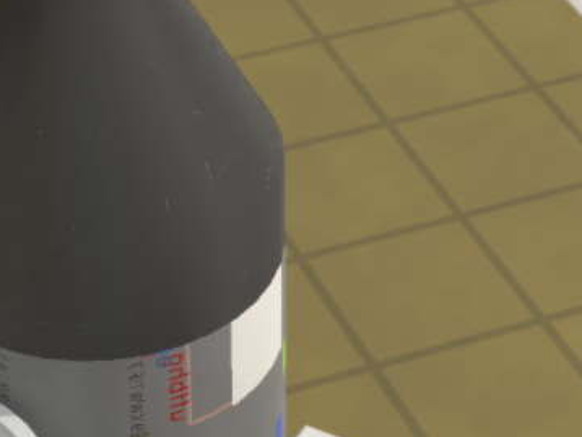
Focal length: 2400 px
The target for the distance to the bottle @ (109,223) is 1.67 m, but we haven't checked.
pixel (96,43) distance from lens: 0.4 m
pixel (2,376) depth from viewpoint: 0.42 m
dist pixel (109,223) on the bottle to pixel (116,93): 0.02 m
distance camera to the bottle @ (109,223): 0.4 m
